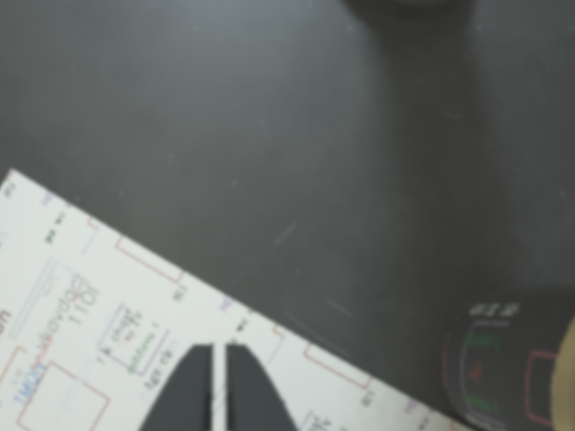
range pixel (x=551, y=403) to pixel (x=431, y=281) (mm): 115
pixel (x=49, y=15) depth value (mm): 271
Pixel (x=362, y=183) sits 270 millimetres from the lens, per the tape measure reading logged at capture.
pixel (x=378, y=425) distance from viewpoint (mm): 250
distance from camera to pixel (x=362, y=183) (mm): 270
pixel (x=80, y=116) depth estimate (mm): 263
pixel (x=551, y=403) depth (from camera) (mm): 154
